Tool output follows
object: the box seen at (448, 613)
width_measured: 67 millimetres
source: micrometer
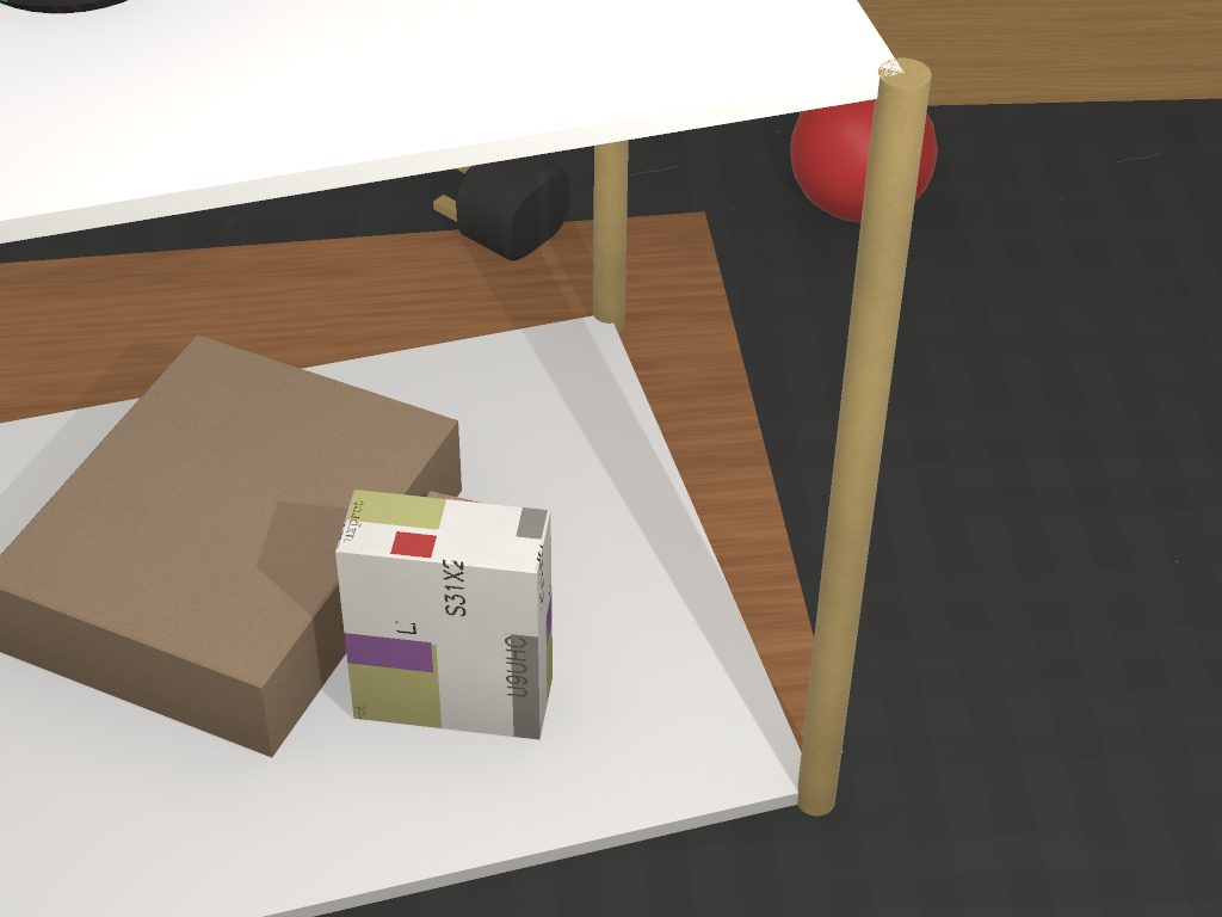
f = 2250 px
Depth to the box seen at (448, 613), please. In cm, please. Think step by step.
Actual span = 6.7 cm (your figure)
Edge pixels: (342, 603), (552, 625)
Apparent span = √((552 − 342)² + (625 − 603)²) = 211 px
Depth = focal length × actual span / apparent span = 2250 × 6.7 / 211 = 71.4 cm
